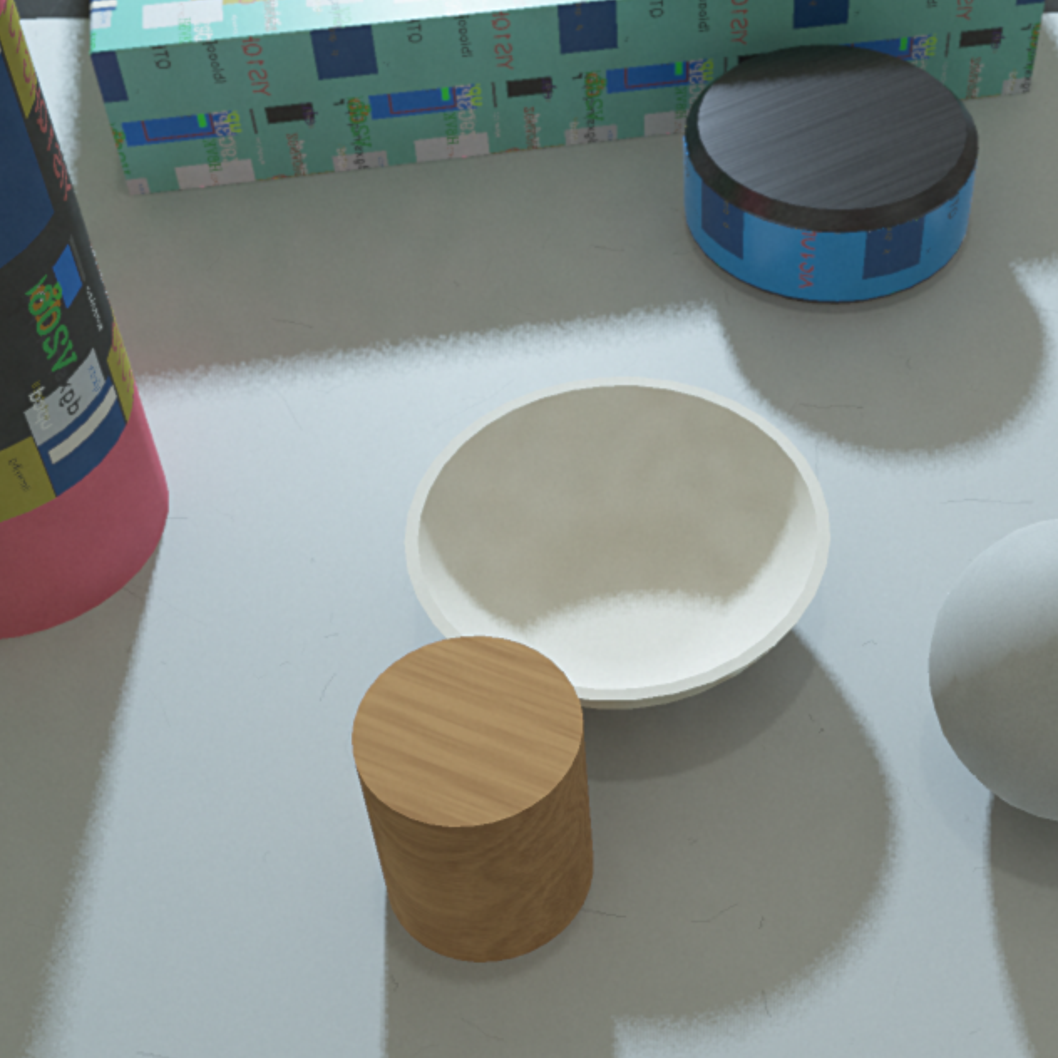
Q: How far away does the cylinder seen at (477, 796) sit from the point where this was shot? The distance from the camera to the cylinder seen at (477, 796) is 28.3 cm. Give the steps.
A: Distance from the camera = 28.3 cm (as stated)
Answer: 28.3 cm
